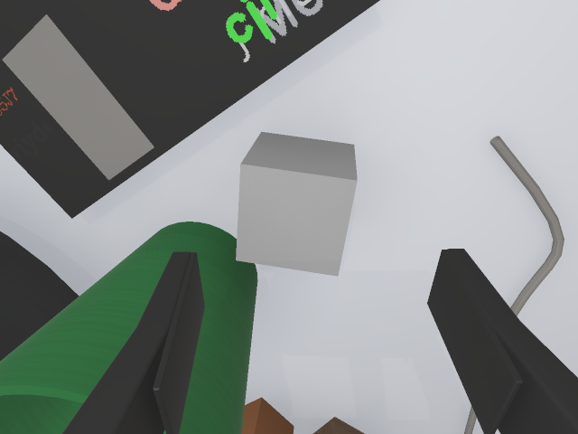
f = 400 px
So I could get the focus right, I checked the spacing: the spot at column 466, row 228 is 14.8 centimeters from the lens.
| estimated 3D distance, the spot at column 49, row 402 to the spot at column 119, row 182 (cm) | 7.5 |
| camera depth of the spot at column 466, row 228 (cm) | 14.8 |
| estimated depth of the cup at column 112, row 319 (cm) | 9.9 |
